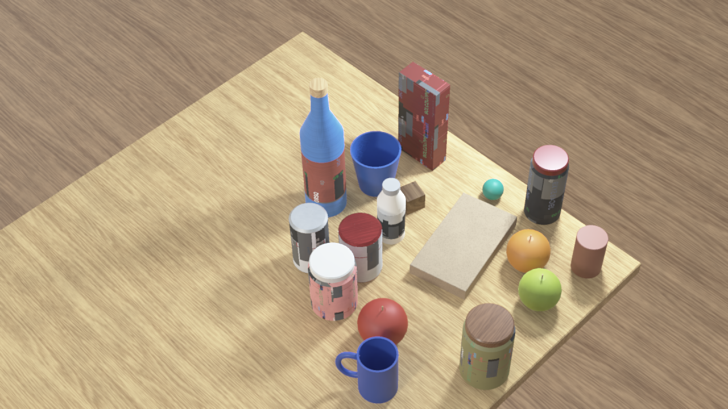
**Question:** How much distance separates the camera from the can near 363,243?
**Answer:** 1.88 m.

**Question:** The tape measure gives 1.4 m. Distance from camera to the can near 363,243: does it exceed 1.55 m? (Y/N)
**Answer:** N.

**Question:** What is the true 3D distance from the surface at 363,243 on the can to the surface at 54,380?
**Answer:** 0.41 m.

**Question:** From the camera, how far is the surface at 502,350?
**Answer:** 1.29 m.

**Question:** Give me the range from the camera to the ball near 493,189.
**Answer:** 1.53 m.

